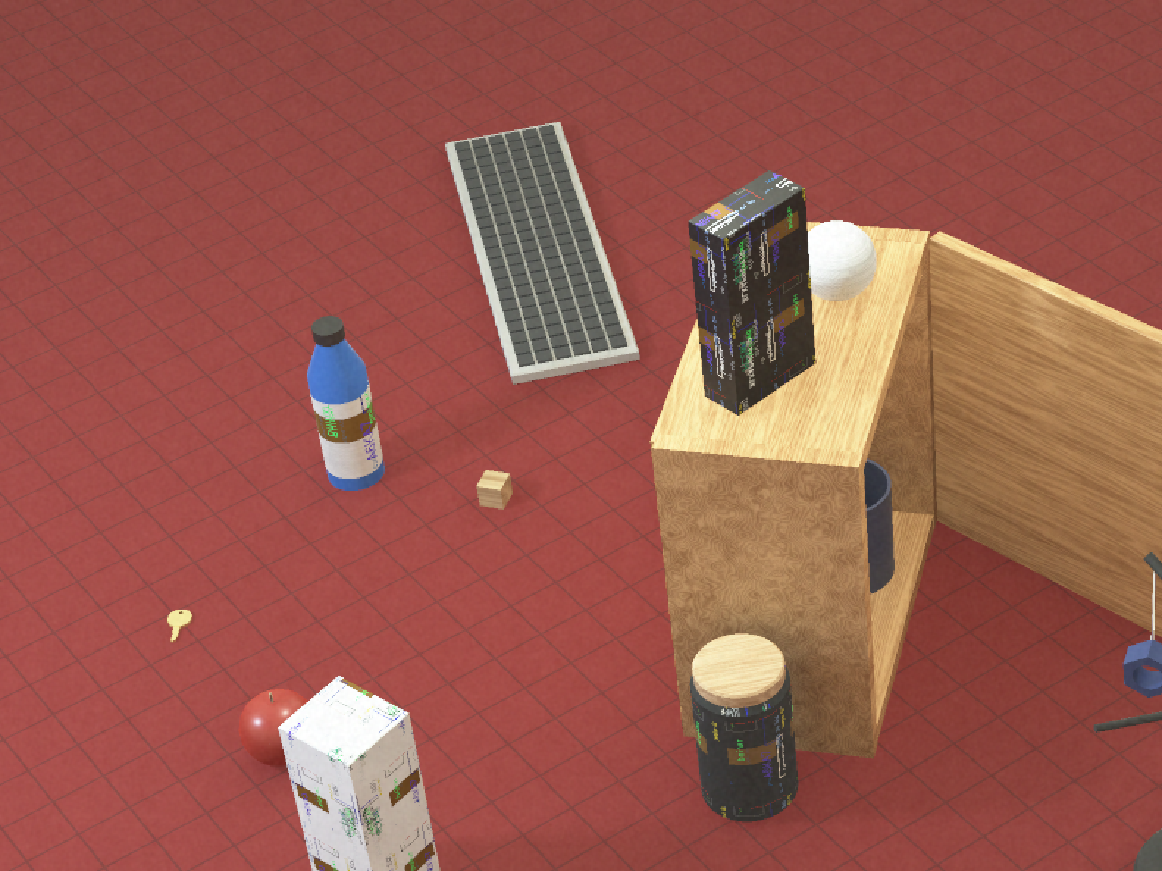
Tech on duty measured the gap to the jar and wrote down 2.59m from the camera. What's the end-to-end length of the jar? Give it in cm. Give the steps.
Distance = 259.0 cm (given)
Edge pixels: (735, 635), (753, 819)
Size in the image = sqrt((753 - 735)^2 + (819 - 635)^2) = 185 px
Focal length ≈ 2970 px
True size = distance * size in the image / focal length = 259.0 * 185 / 2970 = 16.1 cm
